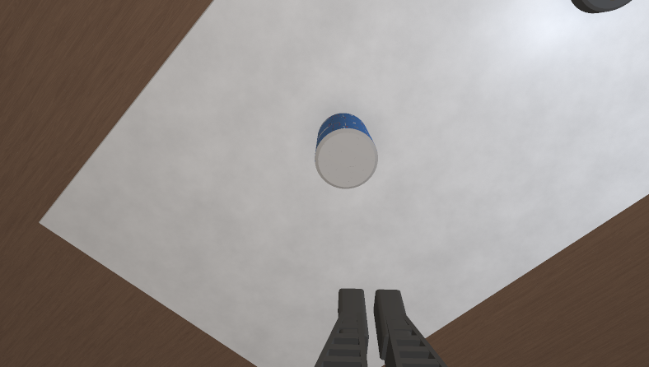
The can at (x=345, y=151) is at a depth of 0.362 metres.
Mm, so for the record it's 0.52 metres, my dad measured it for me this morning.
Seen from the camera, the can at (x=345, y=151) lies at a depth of 0.52 metres.
